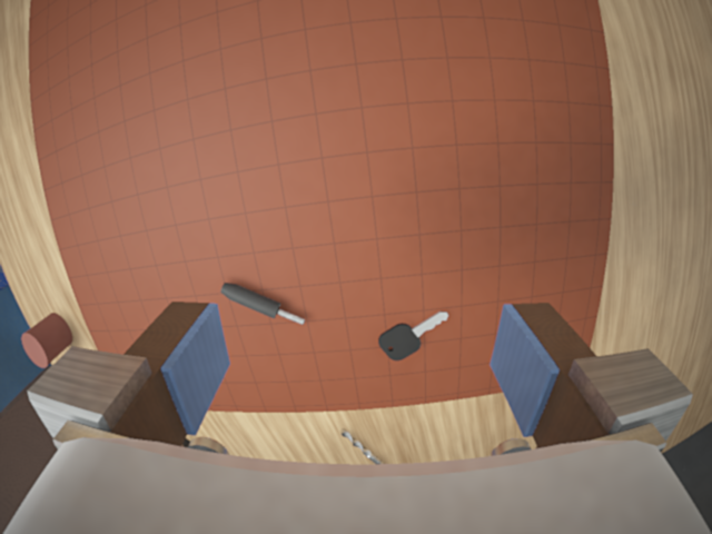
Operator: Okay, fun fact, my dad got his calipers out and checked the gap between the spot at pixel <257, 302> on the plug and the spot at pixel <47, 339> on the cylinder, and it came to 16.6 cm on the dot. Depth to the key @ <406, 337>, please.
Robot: Approximately 17.9 cm.
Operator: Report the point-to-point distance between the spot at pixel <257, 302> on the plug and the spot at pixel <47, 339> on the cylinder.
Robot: 16.6 cm.
